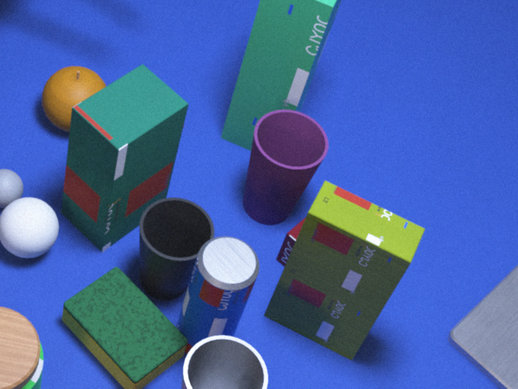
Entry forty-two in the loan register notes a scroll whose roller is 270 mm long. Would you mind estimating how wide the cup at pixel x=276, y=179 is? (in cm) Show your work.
Distance from the camera ≈ 99.8 cm
Edges: (249, 162), (314, 173)
Apparent span = sqrt((314 - 249)^2 + (173 - 162)^2) = 66 px
Focal length ≈ 1040 px
Actual span = distance from the camera * apparent span / focal length = 99.8 * 66 / 1040 = 6.3 cm
